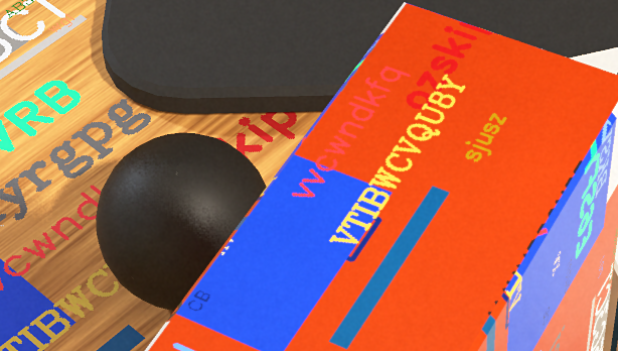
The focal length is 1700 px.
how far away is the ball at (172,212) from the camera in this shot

In camera coordinates, the ball at (172,212) has a depth of 15.3 in.

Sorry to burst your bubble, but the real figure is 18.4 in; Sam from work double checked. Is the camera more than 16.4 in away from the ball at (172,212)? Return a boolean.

true

